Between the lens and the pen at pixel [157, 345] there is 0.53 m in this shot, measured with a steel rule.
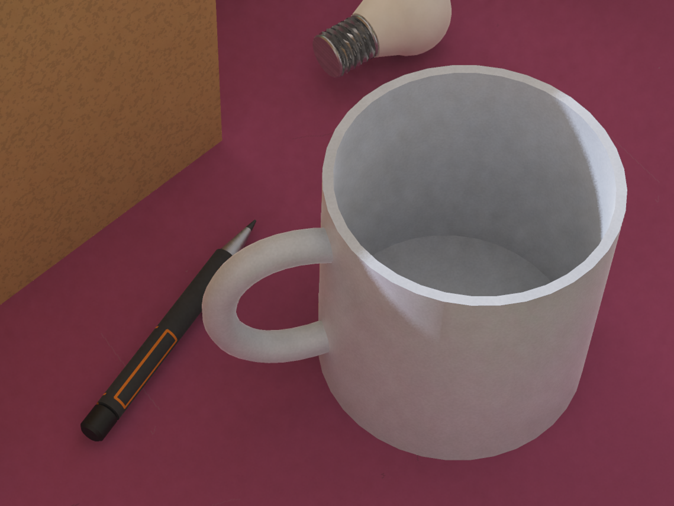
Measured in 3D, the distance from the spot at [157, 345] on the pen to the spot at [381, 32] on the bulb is 0.14 m.
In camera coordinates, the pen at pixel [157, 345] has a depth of 0.53 m.
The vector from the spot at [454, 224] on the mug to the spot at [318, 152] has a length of 0.06 m.
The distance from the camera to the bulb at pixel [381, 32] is 0.59 m.
